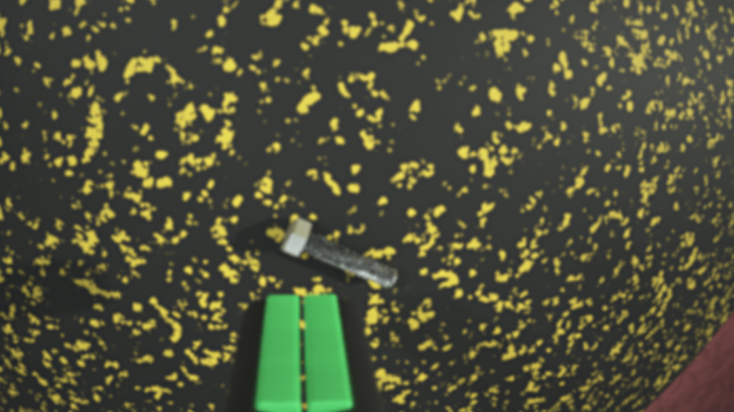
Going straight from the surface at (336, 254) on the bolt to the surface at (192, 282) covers 61 millimetres.
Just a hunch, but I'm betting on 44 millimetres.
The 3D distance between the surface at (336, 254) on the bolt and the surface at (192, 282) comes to 61 millimetres.
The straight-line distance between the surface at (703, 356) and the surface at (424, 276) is 2119 millimetres.
